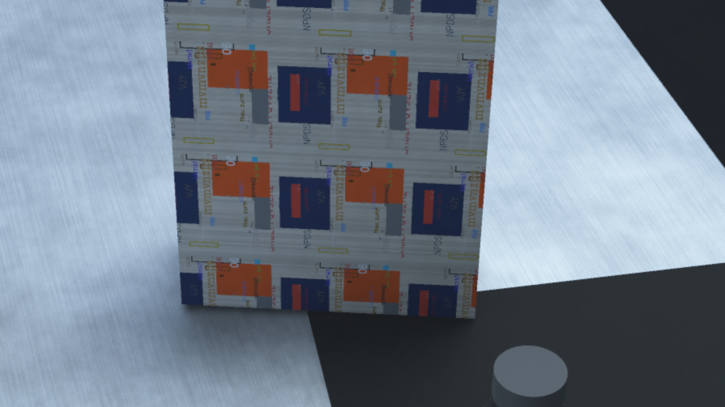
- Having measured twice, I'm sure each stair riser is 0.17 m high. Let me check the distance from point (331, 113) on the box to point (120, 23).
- 0.348 m
